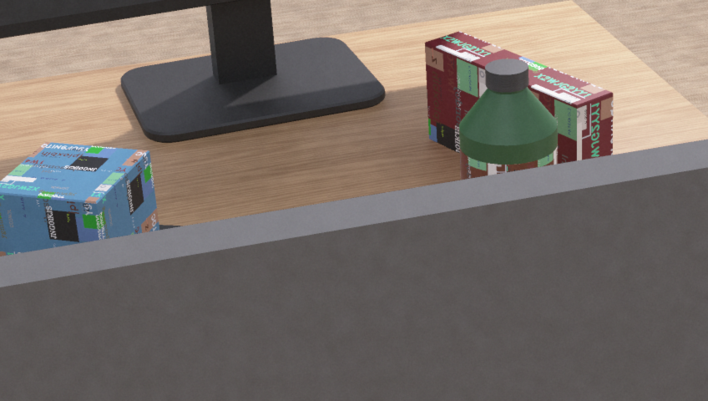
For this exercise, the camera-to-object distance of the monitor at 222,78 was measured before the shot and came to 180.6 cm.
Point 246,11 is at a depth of 178.2 cm.
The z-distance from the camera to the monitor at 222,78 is 180.6 cm.
